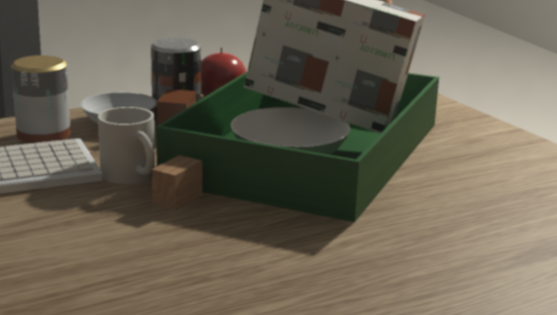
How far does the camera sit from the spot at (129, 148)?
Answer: Around 1177 millimeters
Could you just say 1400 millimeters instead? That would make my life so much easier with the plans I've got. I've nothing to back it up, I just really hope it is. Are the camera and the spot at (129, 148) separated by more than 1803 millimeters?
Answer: No
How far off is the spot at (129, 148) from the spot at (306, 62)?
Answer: Around 273 millimeters
